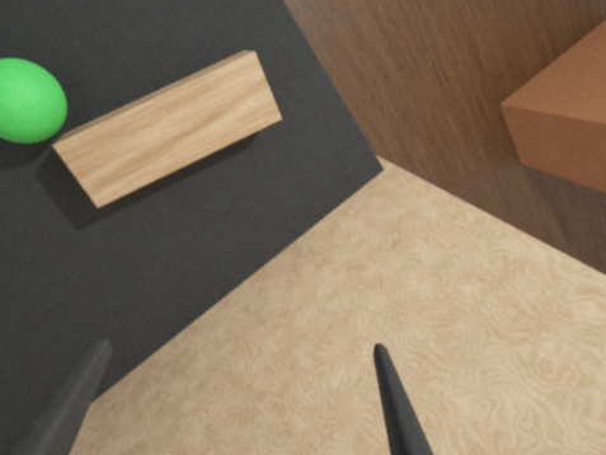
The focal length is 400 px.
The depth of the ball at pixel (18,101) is 10.2 inches.
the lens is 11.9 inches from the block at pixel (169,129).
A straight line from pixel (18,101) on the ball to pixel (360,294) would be 10.7 inches long.
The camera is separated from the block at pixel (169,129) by 11.9 inches.
